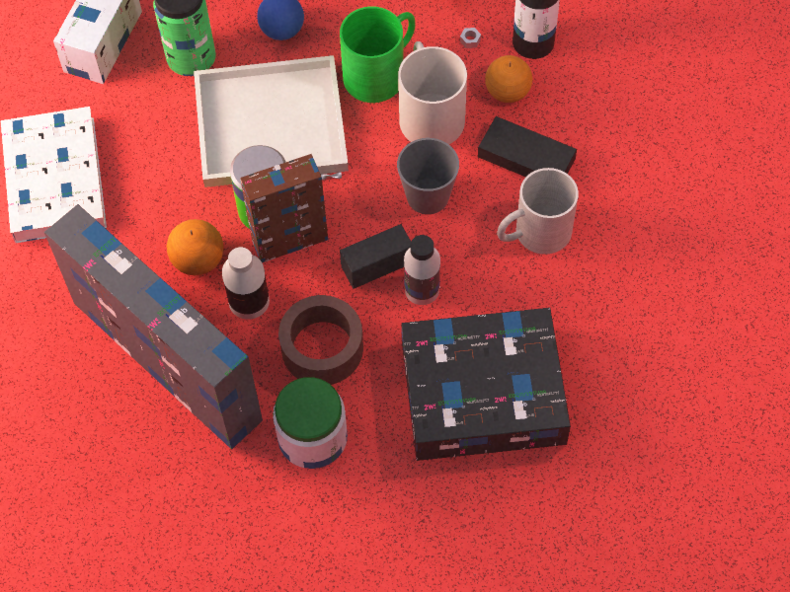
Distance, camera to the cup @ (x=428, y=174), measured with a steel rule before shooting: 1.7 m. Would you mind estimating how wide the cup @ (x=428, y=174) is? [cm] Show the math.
Depth ≈ 170.0 cm, as given
Edges: (400, 176), (456, 176)
Span in the image = 456 - 400 = 56 px
Focal length ≈ 1630 px
Actual span = depth · span in the image / focal length = 170.0 · 56 / 1630 = 5.8 cm
